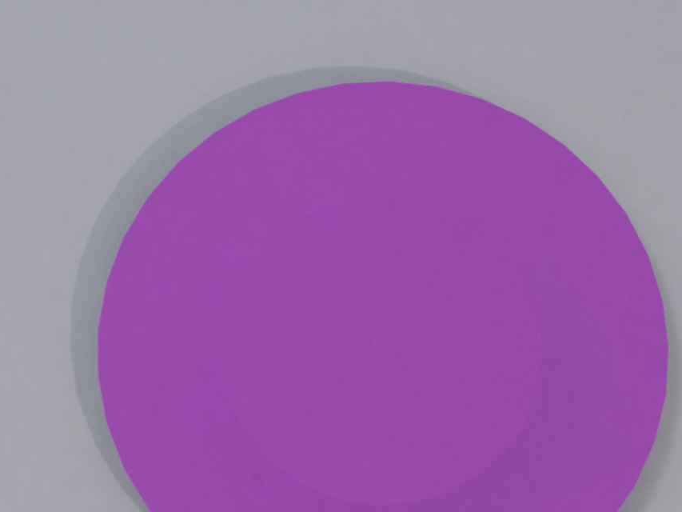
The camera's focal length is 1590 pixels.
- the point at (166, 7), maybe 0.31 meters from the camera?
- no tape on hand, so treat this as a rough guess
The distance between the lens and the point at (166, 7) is 0.649 meters.
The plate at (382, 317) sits 0.598 meters from the camera.
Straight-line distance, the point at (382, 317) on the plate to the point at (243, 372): 0.056 meters.
